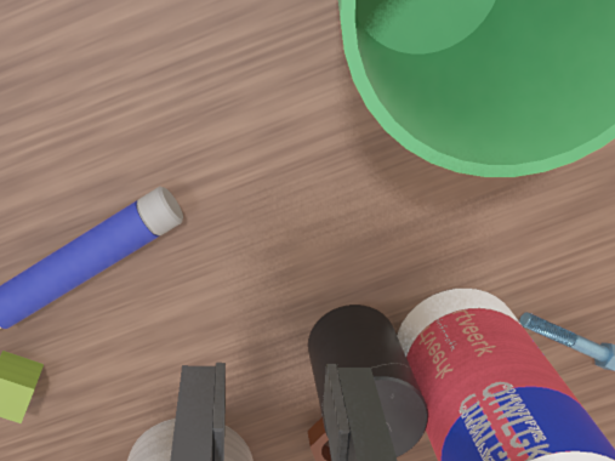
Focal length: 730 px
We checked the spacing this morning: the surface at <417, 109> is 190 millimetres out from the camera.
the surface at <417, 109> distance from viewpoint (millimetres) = 190
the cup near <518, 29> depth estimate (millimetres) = 219
